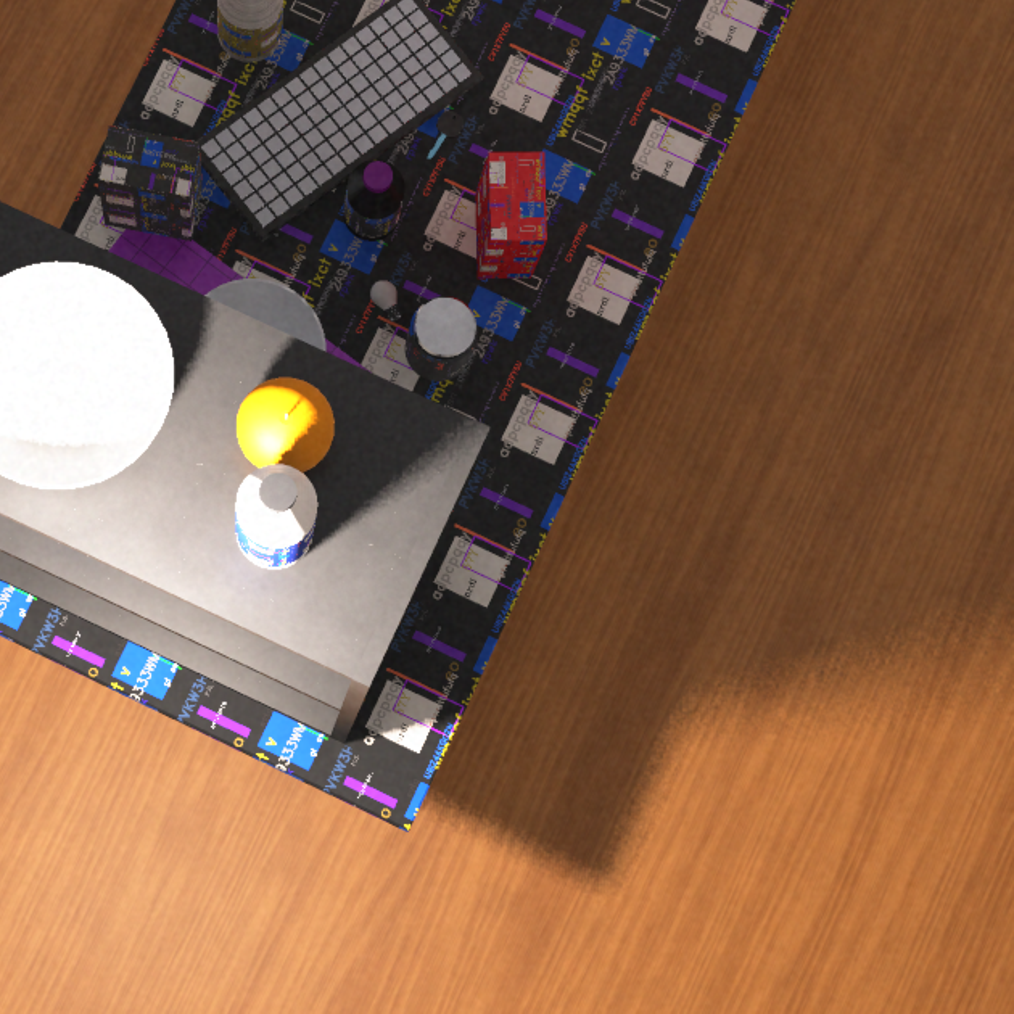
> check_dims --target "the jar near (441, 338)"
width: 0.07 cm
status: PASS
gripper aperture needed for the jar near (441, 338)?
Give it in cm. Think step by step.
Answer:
0.07 cm can't be right, so I'll go by the picture.
Distance from the camera ≈ 299.3 cm
Edges: (410, 327), (472, 350)
Apparent span = √((472 − 410)² + (350 − 327)²) = 66 px
Focal length ≈ 2920 px
Actual span = distance from the camera × apparent span ÷ focal length = 299.3 × 66 ÷ 2920 = 6.8 cm
